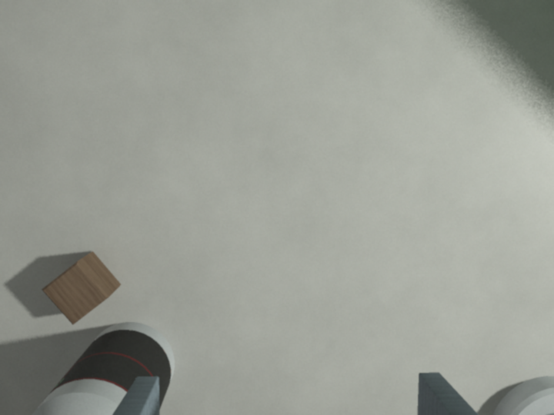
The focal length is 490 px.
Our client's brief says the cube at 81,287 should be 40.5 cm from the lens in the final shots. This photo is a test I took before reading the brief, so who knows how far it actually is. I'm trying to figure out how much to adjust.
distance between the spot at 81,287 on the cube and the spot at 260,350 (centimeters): 13.9
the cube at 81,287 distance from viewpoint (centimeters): 33.1
